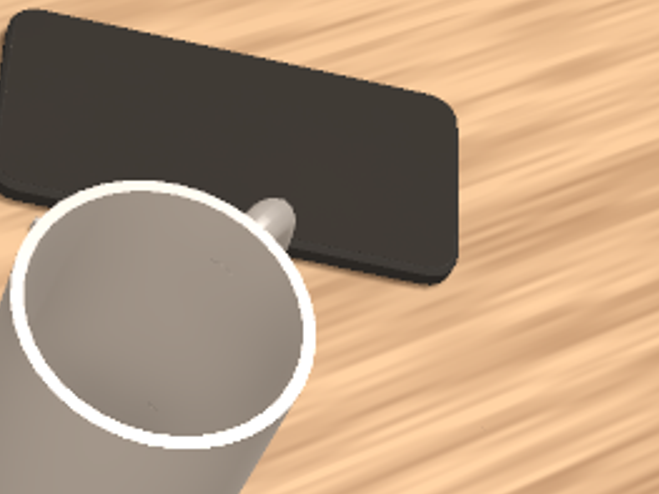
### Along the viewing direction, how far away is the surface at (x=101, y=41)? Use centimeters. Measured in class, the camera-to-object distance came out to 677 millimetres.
67.7 centimetres

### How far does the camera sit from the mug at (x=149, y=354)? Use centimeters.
57.9 centimetres

